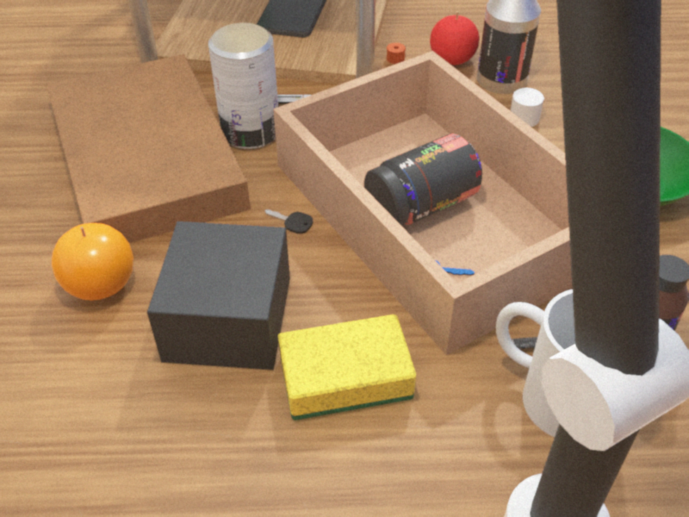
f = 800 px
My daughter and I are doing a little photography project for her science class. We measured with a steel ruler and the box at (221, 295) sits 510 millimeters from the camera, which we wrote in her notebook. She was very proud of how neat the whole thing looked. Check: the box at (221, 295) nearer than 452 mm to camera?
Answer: no
